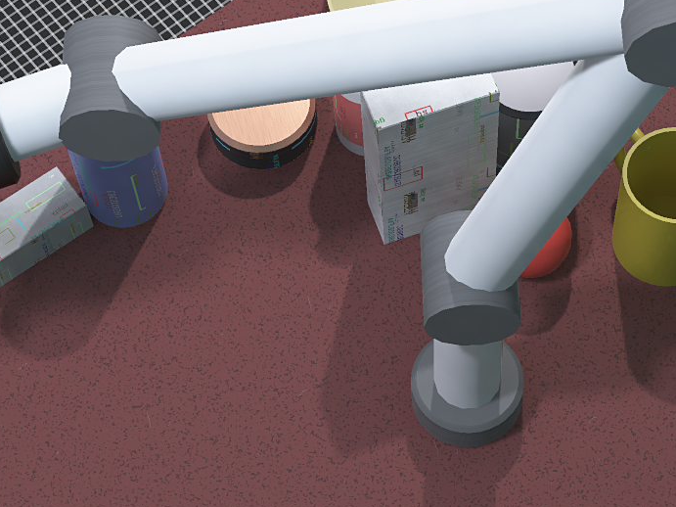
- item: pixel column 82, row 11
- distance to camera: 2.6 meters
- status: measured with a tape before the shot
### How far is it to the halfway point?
That would be 1.3 meters.

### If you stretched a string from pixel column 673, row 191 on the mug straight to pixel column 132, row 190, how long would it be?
It comes to 0.41 meters.

